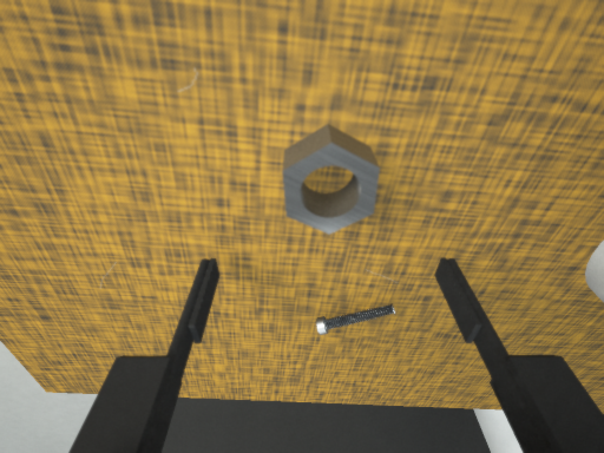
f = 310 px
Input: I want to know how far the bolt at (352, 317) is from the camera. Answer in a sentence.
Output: Along the camera's viewing axis, the bolt at (352, 317) is 13.6 centimeters out.
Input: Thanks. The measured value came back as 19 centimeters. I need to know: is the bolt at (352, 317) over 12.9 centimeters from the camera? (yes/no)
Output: yes
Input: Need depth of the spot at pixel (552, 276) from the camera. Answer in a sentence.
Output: The camera sees the spot at pixel (552, 276) at a depth of 17.8 centimeters.
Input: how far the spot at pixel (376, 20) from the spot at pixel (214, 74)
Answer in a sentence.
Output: Taking depth into account, the spot at pixel (376, 20) and the spot at pixel (214, 74) are 5.9 centimeters apart.
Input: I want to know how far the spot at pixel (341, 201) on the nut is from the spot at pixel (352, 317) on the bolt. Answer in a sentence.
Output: A string stretched from the spot at pixel (341, 201) on the nut to the spot at pixel (352, 317) on the bolt would measure 8.8 centimeters.
